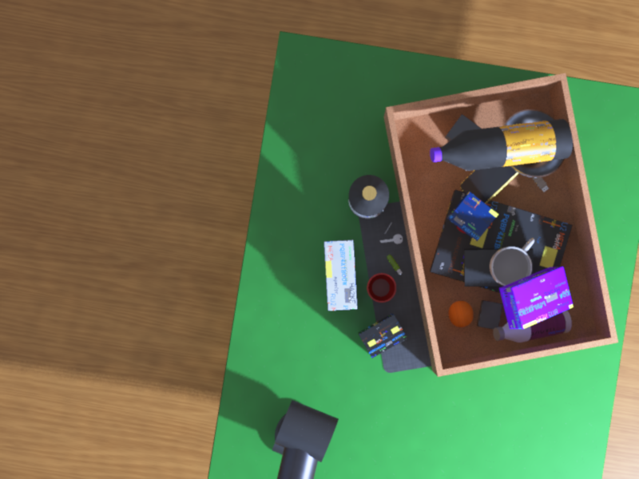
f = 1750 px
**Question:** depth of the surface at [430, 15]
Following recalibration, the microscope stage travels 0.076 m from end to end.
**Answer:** 4.73 m

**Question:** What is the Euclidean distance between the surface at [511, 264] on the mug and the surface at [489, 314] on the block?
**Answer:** 0.13 m

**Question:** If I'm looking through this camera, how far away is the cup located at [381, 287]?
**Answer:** 4.03 m

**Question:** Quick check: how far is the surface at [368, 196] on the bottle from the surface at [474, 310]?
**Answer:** 0.47 m

